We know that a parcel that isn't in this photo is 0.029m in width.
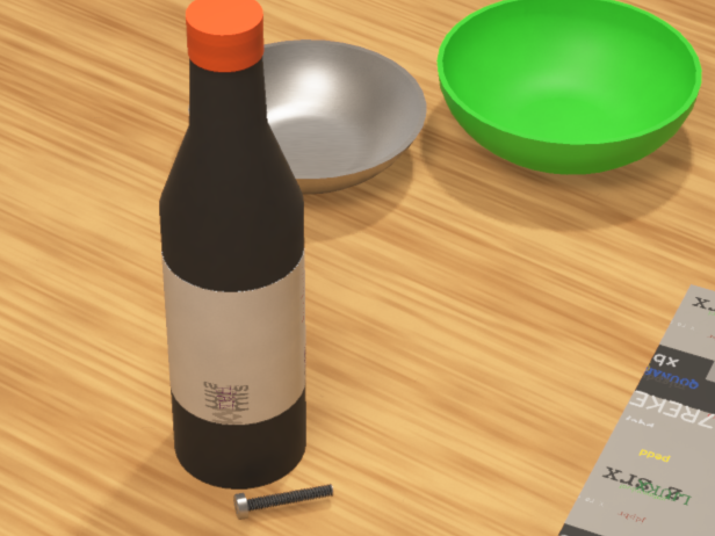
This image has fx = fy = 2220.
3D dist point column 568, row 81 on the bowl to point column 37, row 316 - 0.33m
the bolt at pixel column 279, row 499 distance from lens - 0.967m
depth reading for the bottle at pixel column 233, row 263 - 0.899m
